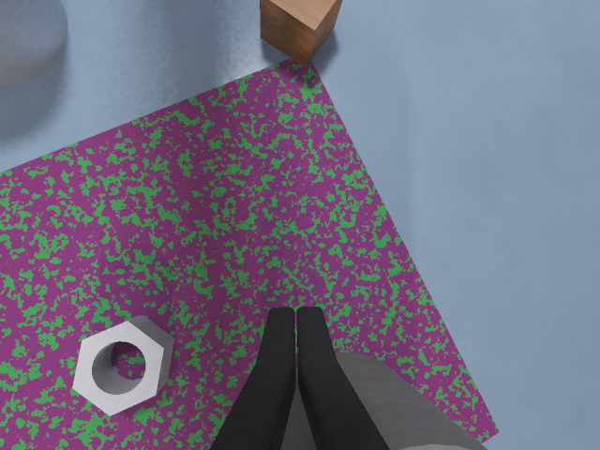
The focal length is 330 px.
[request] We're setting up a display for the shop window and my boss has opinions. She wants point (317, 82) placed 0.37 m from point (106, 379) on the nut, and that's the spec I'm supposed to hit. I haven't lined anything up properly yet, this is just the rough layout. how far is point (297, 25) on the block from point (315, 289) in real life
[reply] about 0.147 m
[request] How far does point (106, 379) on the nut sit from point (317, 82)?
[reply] about 0.205 m
